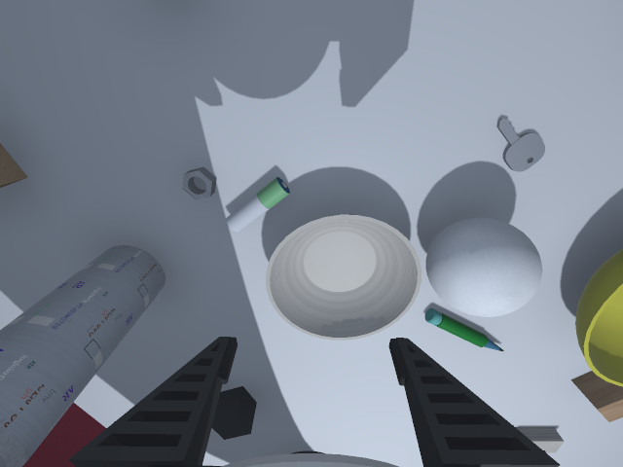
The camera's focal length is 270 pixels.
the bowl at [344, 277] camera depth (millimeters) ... 228
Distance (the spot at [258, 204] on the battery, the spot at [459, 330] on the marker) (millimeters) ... 208
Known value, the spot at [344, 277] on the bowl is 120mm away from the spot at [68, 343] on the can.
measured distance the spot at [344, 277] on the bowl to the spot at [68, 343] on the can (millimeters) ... 120
